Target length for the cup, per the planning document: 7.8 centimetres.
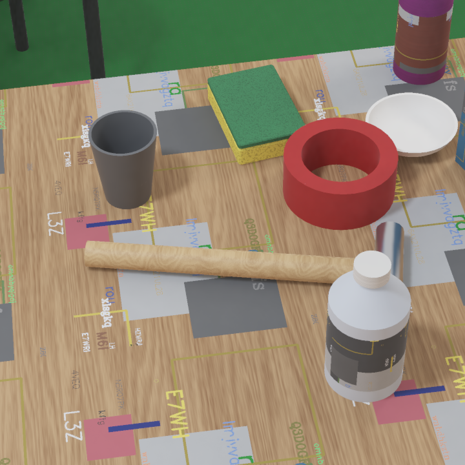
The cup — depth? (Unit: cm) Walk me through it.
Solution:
Physical size ≈ 9.6 cm
Endpoints: (122, 110), (122, 208)
Apparent size = 208 − 110 = 98 px
Focal length ≈ 1390 px
Distance from the camera = focal length × physical size ÷ apparent size = 1390 × 9.6 ÷ 98 = 136.2 cm
